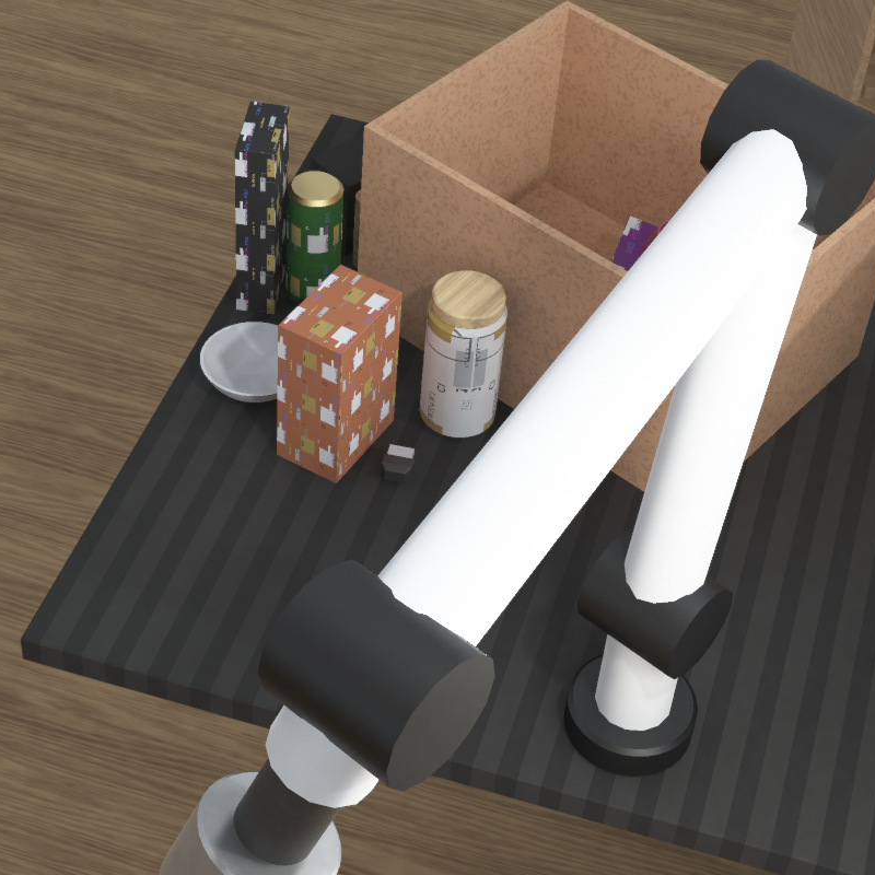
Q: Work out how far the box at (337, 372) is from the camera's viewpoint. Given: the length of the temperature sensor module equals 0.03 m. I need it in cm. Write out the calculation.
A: True span ≈ 19.1 cm
Endpoints: (328, 479), (343, 266)
Apparent span = √((343 - 328)² + (479 - 266)²) = 214 px
Focal length ≈ 1950 px
Distance = focal length × true span / apparent span = 1950 × 19.1 / 214 = 174.0 cm
